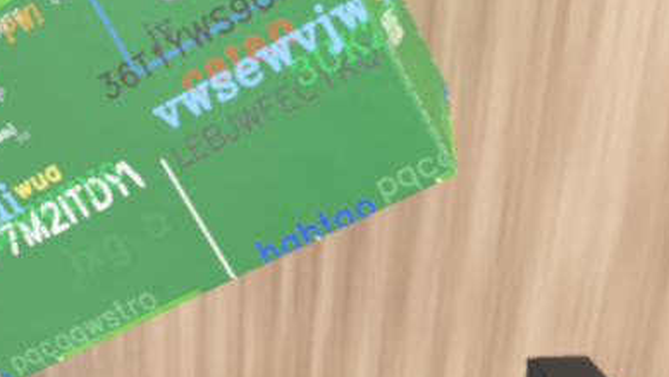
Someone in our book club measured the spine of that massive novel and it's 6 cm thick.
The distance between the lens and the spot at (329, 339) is 22 cm.
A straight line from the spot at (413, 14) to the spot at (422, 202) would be 5 cm long.
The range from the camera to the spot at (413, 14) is 19 cm.
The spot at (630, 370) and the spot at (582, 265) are 4 cm apart.
